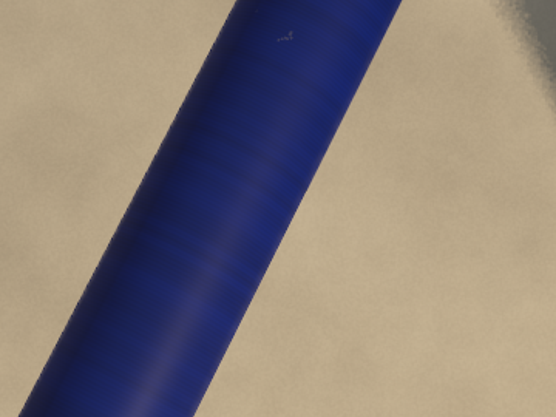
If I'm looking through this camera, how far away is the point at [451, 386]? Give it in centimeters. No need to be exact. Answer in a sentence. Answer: The distance from the camera to the point at [451, 386] is 38 centimeters.
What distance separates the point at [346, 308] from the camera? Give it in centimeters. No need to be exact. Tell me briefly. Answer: The point at [346, 308] is at a depth of 39 centimeters.
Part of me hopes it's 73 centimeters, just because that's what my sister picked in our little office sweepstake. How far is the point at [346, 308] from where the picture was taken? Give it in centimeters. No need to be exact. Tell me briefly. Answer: The depth at the point at [346, 308] is 39 centimeters.
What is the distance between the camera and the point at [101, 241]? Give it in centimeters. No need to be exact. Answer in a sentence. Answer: The range from the camera to the point at [101, 241] is 39 centimeters.
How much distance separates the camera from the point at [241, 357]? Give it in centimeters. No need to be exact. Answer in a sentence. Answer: In camera coordinates, the point at [241, 357] has a depth of 38 centimeters.
